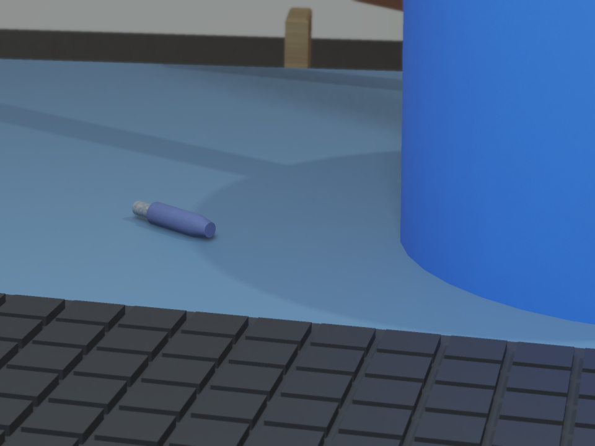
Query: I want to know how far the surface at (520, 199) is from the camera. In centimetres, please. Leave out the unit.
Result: 53.4
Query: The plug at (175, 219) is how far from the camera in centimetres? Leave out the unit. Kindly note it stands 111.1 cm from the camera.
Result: 111.1
